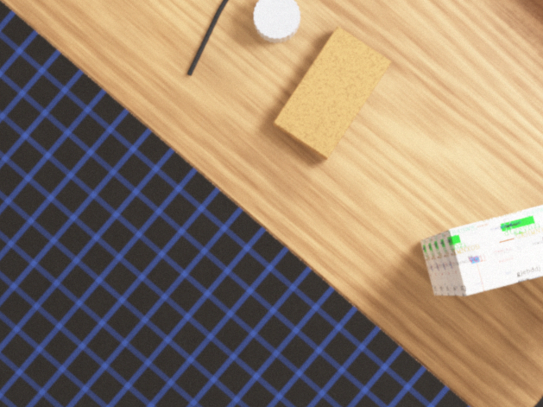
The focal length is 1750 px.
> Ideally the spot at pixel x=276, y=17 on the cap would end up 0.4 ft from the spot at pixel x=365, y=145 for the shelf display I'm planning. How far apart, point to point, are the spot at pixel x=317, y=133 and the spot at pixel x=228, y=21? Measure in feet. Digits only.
0.5
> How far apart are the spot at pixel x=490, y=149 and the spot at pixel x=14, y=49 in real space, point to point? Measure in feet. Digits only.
3.5
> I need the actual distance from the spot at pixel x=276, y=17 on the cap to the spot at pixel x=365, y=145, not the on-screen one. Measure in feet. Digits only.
0.5
